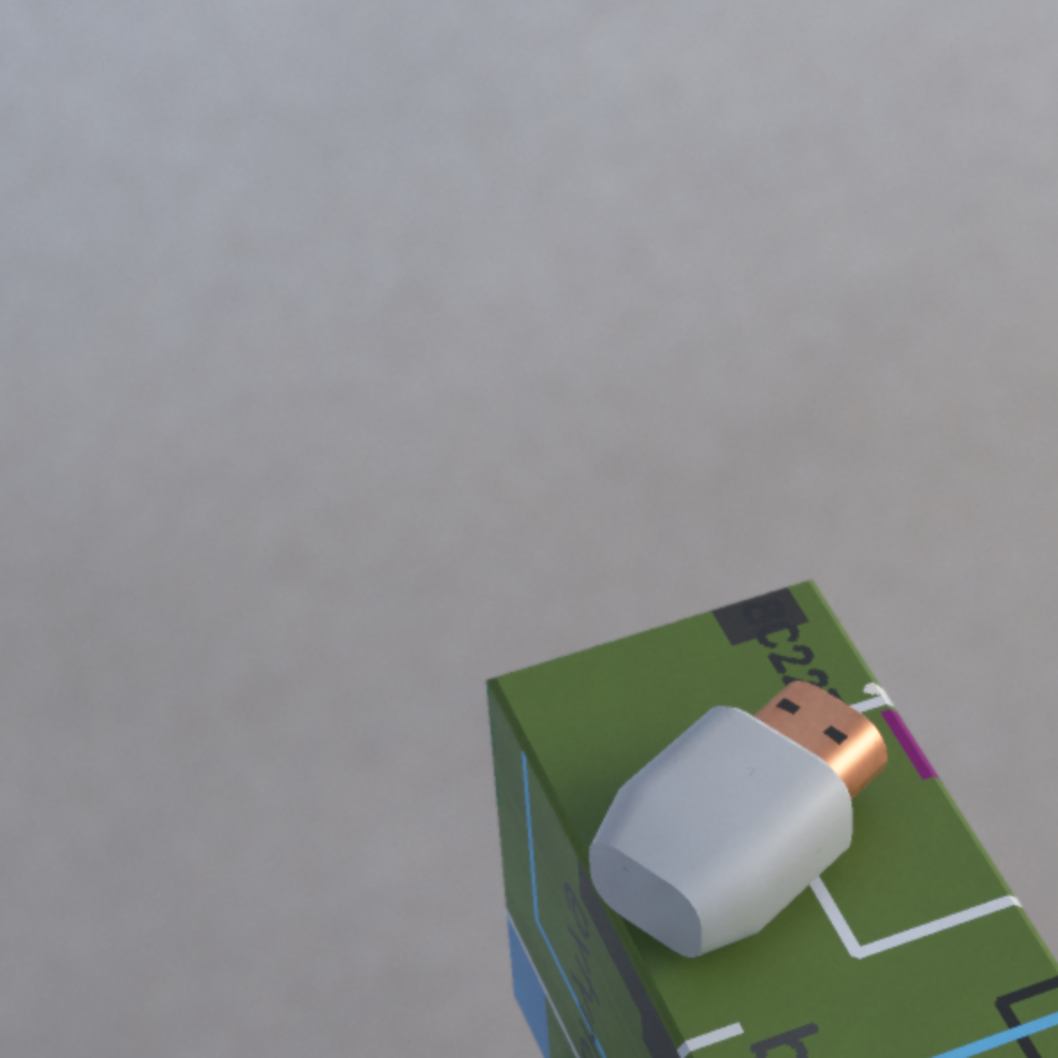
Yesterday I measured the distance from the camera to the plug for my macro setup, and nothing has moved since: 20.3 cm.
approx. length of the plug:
2.1 cm
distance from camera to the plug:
20.3 cm
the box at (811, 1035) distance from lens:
20.2 cm
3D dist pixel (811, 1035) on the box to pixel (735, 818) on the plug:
1.5 cm
